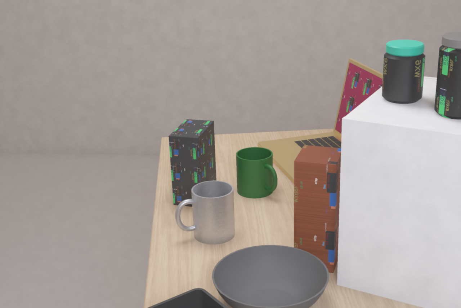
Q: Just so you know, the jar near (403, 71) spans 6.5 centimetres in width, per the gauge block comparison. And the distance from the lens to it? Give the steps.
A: Real span ≈ 6.5 cm, as given
Edges: (383, 70), (424, 72)
Apparent span = √((424 - 383)² + (72 - 70)²) = 41 px
Focal length ≈ 670 px
Distance from the camera = focal length · real span / apparent span = 670 · 6.5 / 41 = 106.2 cm
